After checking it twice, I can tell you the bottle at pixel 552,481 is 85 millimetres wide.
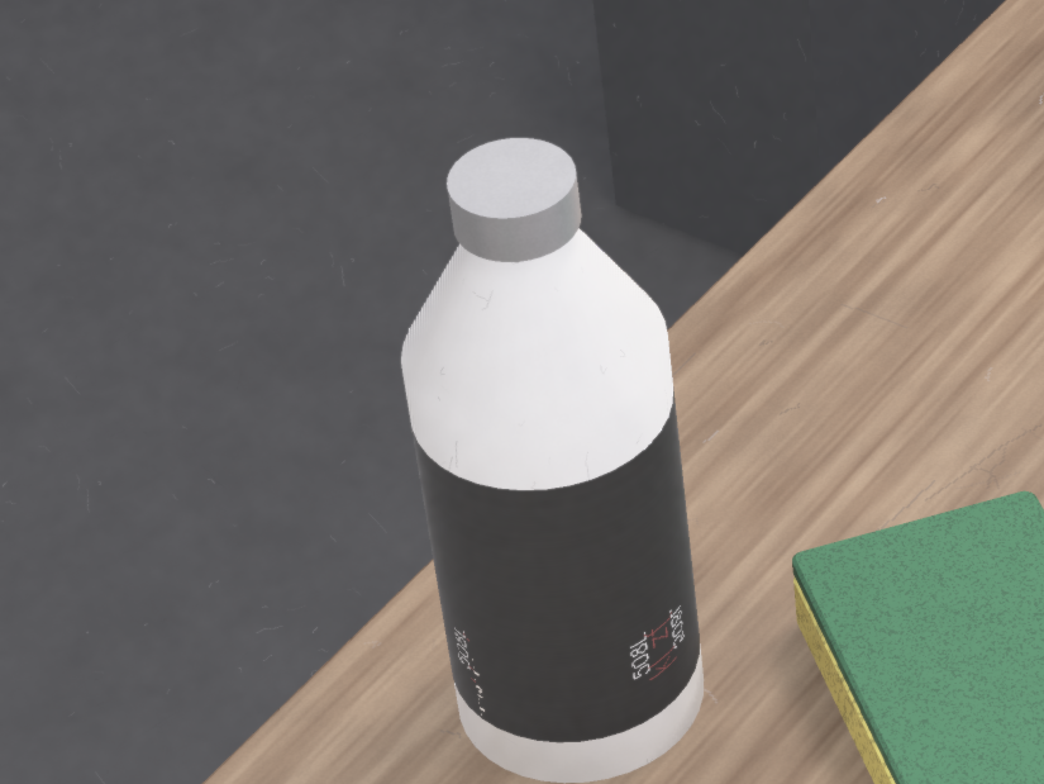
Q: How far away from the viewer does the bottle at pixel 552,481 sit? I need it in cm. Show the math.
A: Real size: about 8.5 cm, as given
Edge pixels: (421, 480), (678, 439)
Apparent size = sqrt((678 - 421)^2 + (480 - 439)^2) = 260 px
Focal length: about 3830 px
Depth = focal length * real size / apparent size = 3830 * 8.5 / 260 = 125.2 cm
